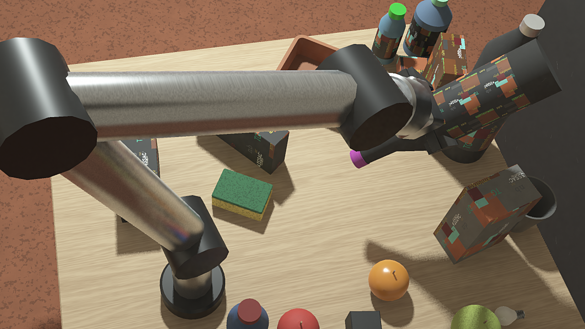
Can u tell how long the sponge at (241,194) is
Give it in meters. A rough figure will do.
0.09 m.
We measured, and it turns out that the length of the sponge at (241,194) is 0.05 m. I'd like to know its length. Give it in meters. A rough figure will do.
0.05 m.
